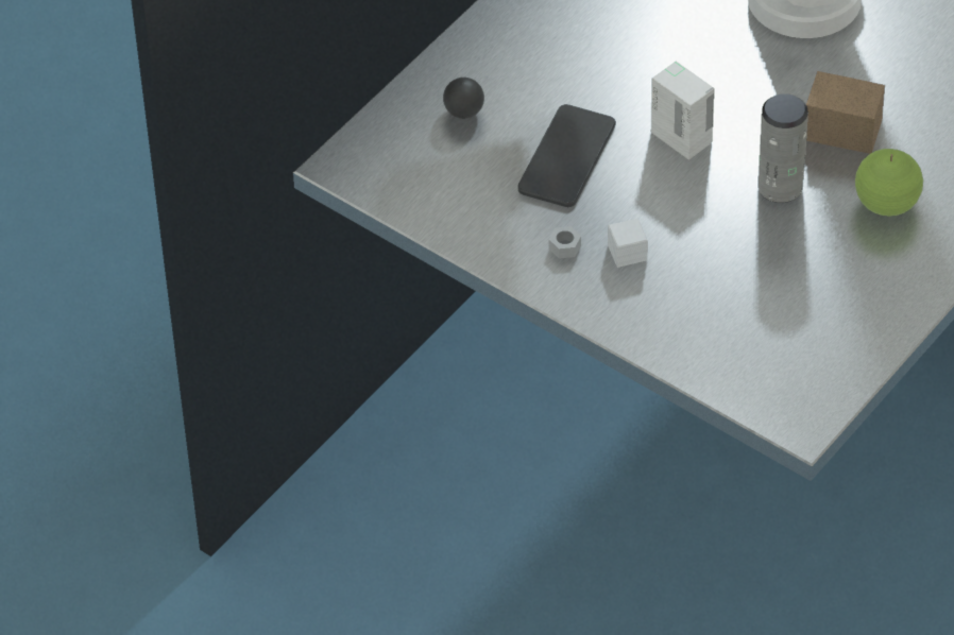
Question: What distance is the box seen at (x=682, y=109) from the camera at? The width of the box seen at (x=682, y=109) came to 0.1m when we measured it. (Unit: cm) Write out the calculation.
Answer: Real span ≈ 10.0 cm (your figure)
Edges: (651, 109), (713, 111)
Apparent span = √((713 − 651)² + (111 − 109)²) = 62 px
Focal length ≈ 3820 px
Depth = focal length × real span / apparent span = 3820 × 10.0 / 62 = 616.1 cm
